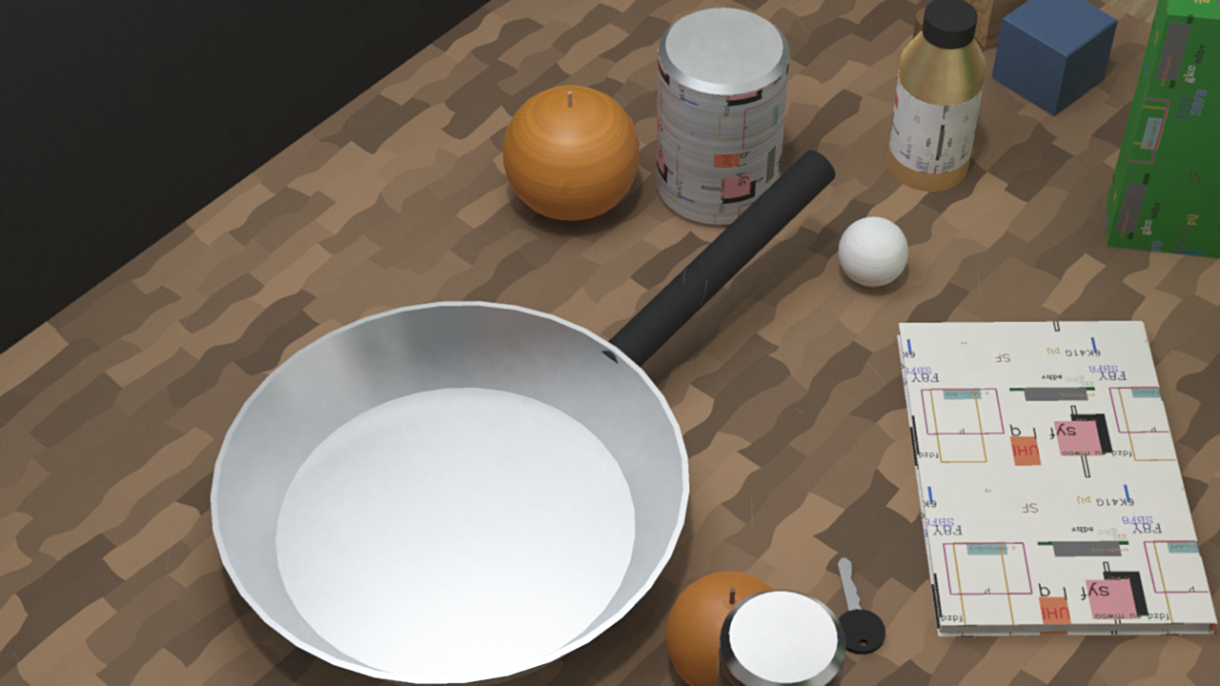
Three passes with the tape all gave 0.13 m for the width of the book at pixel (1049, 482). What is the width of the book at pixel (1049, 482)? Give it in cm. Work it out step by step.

Real size ≈ 13.0 cm (given)
There's nothing to calculate: the width is 13.0 cm.
